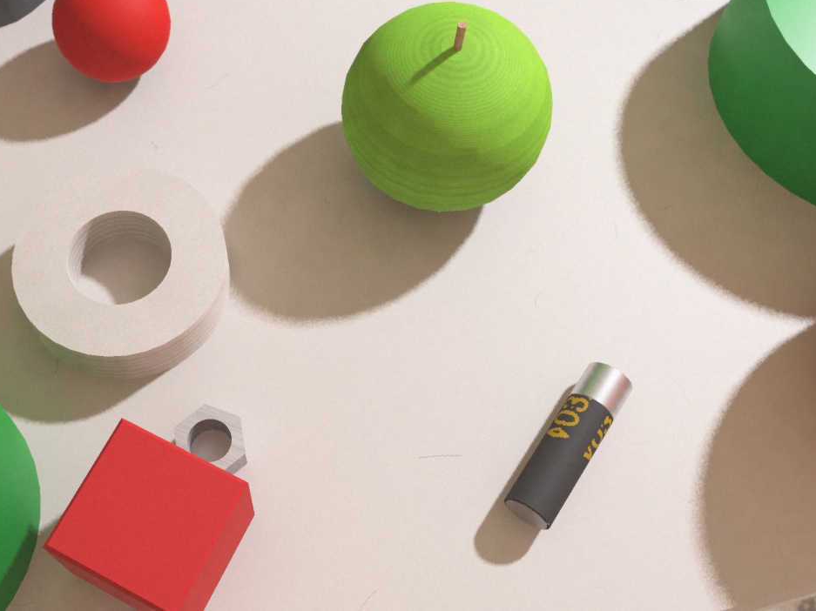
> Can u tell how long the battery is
5.2 cm
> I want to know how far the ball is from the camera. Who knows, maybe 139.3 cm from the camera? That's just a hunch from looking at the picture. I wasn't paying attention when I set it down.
33.4 cm
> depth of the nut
30.4 cm
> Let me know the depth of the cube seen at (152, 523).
26.1 cm
